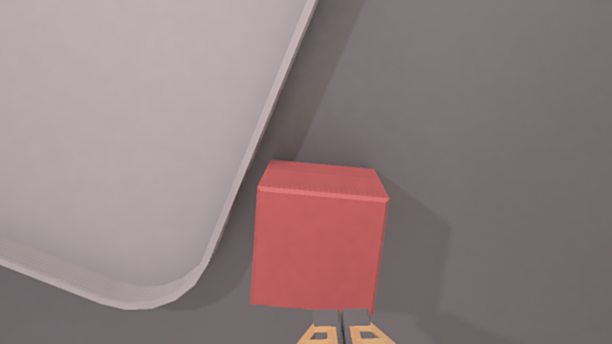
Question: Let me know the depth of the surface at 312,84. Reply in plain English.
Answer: The surface at 312,84 is at a depth of 207 millimetres.

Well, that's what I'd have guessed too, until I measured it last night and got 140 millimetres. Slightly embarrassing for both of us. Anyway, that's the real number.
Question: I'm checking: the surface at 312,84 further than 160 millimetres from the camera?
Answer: no

